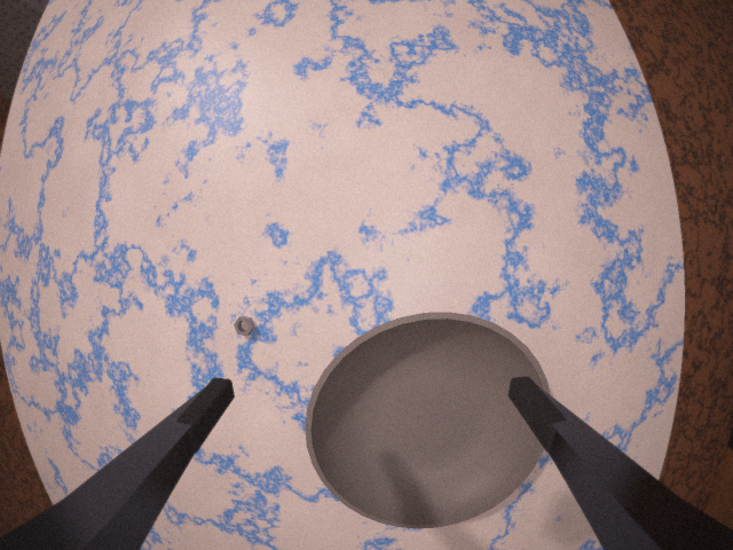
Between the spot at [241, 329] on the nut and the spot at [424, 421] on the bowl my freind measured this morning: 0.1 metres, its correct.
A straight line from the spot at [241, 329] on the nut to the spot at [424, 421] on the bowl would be 0.1 metres long.
